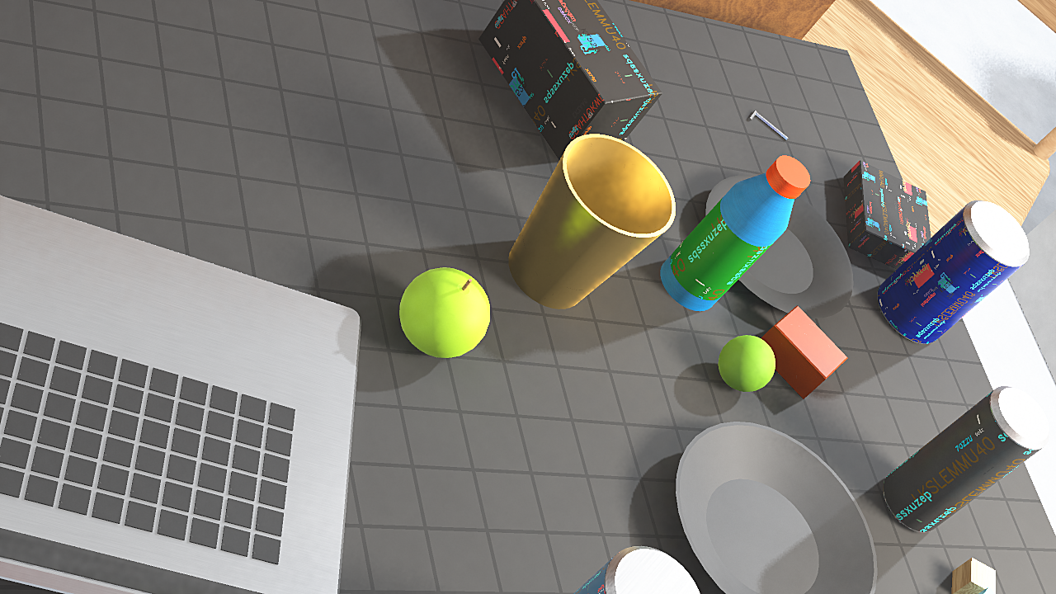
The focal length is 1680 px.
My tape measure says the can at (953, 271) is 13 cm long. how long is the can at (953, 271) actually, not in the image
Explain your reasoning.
True span ≈ 13.0 cm (from the question)
No estimate is needed, so the answer is 13.0 cm.
